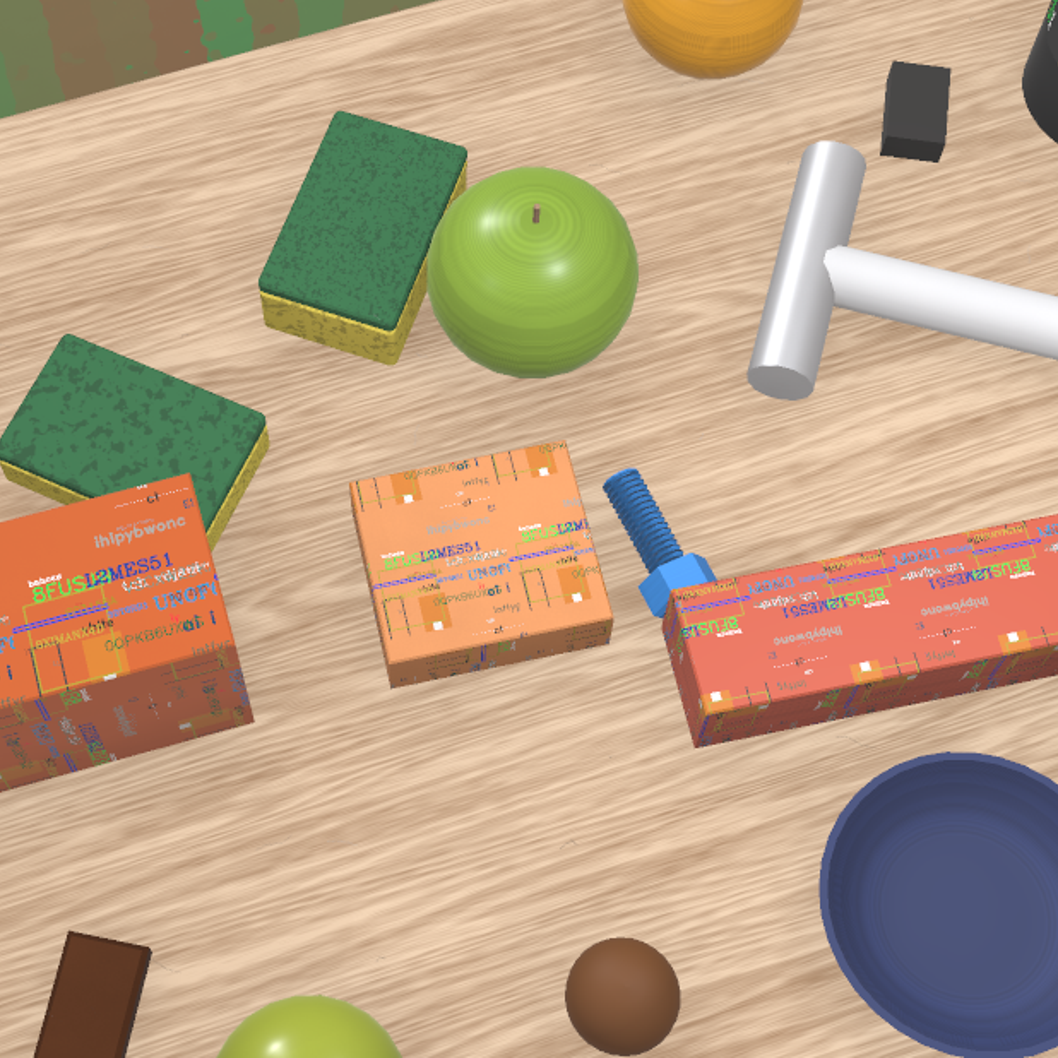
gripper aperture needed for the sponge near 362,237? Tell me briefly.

I'd estimate 6cm.

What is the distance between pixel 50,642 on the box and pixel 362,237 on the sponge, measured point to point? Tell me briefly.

Roughly 22.3cm.

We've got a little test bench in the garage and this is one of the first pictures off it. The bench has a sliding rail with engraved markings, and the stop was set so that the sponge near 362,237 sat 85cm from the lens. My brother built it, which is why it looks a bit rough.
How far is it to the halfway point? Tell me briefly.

It works out to 42.5cm.

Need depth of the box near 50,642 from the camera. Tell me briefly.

Depth: 72.4cm.

